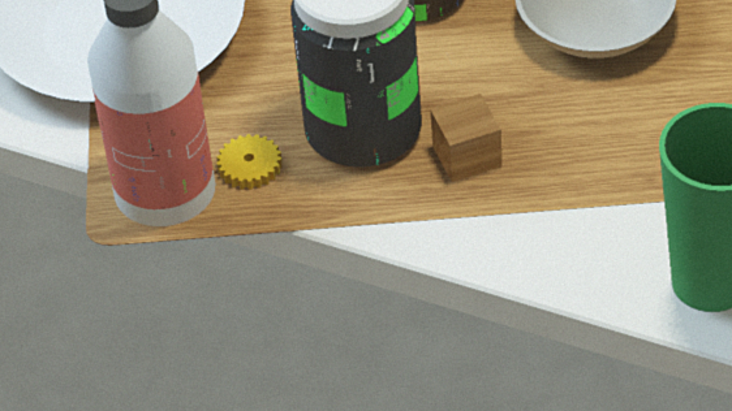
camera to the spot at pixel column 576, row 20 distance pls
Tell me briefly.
The spot at pixel column 576, row 20 sits about 1.6 m away.
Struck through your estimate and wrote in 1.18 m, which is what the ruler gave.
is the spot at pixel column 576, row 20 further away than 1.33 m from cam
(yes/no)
No
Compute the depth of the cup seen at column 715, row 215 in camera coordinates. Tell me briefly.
The depth is 1.01 m.
